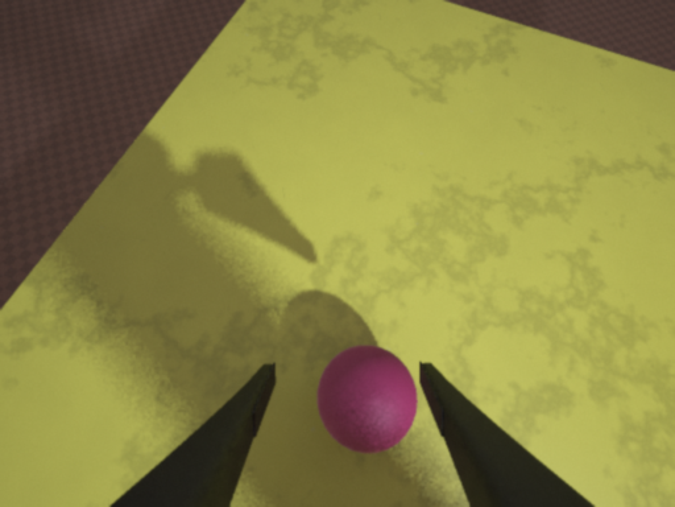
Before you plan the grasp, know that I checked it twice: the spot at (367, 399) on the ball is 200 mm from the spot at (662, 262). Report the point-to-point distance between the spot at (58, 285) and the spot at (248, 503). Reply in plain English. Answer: 146 mm
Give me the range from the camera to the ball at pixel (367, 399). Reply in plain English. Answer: 133 mm from the camera.
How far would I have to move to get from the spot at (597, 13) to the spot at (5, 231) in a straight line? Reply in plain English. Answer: 1973 mm
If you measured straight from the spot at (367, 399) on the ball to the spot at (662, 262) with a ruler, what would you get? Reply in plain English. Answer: Straight line: 200 mm.
